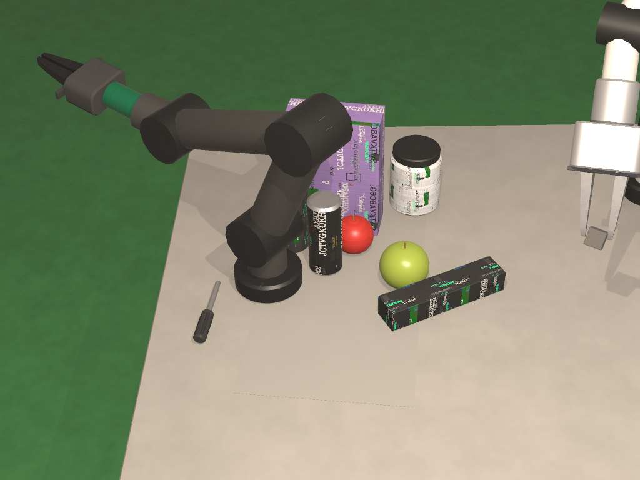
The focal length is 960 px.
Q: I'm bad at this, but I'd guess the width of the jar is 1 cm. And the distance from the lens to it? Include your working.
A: Physical size: about 8.2 cm
Edges: (390, 174), (440, 176)
Size in the image = sqrt((440 - 390)^2 + (176 - 174)^2) = 50 px
Distance = focal length * physical size / size in the image = 960 * 8.2 / 50 = 157.4 cm
